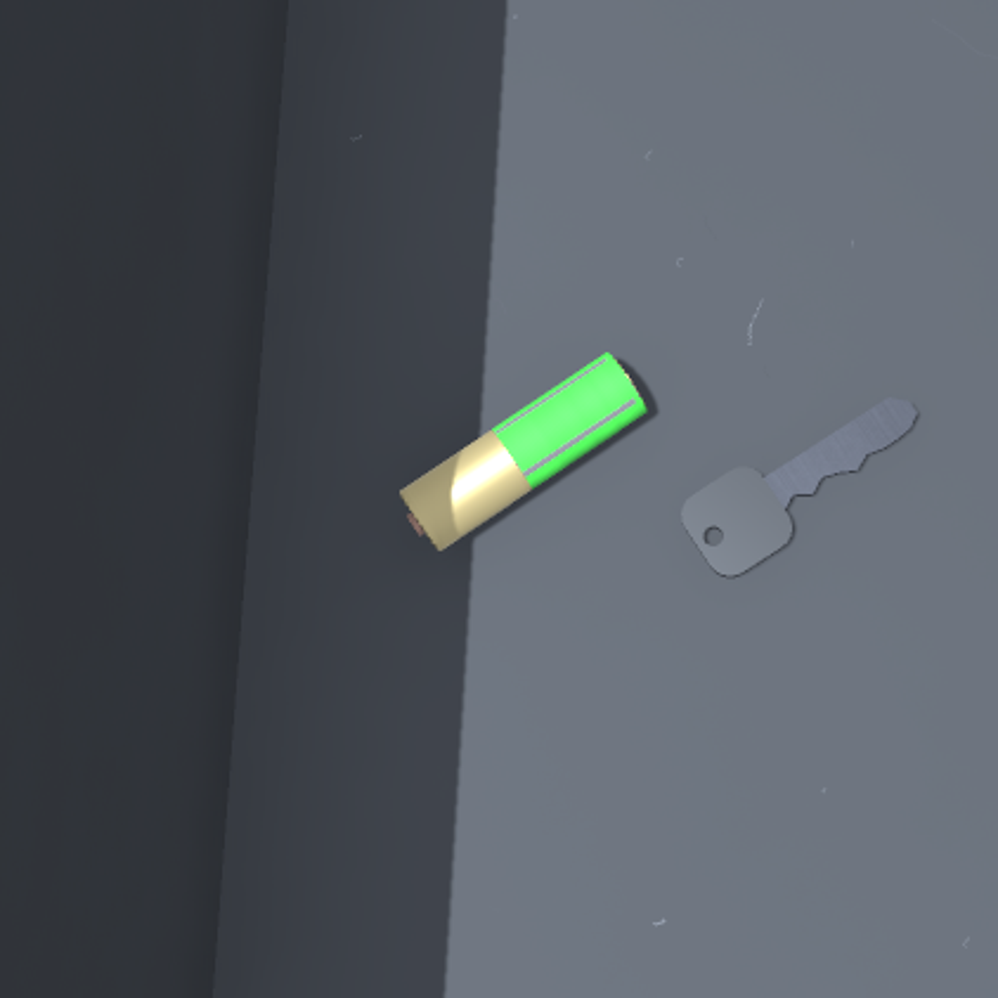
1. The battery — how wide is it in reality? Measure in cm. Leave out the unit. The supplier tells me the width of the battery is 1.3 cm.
1.3
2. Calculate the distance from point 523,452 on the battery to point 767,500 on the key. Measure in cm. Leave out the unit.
4.8
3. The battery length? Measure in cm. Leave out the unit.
4.9
